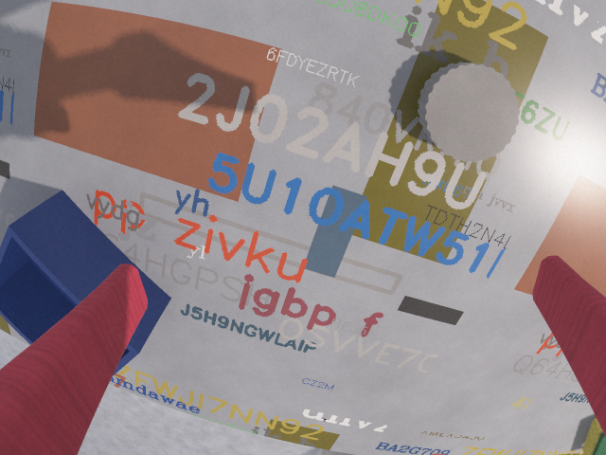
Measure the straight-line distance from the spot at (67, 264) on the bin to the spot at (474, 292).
About 9.7 inches.
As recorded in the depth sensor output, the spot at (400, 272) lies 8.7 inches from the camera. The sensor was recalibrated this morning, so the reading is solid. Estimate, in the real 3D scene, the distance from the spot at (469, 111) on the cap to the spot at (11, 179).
About 11.5 inches.
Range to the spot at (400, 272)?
8.7 inches.
